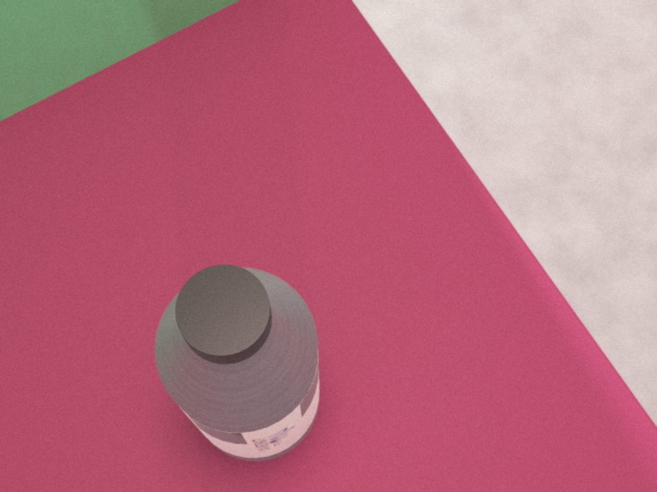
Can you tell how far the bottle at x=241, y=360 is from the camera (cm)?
30.2 centimetres.
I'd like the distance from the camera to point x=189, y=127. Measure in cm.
49.4 centimetres.
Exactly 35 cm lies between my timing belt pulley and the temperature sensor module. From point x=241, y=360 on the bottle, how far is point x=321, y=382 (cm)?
15.2 centimetres.
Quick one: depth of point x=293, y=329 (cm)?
32.7 centimetres.
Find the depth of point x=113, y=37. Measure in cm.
48.7 centimetres.
